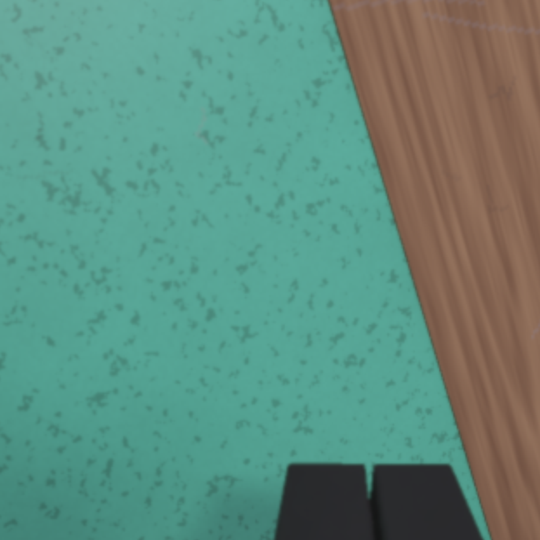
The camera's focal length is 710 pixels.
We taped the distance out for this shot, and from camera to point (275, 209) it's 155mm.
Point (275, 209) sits 155mm from the camera.
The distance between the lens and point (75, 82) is 138mm.
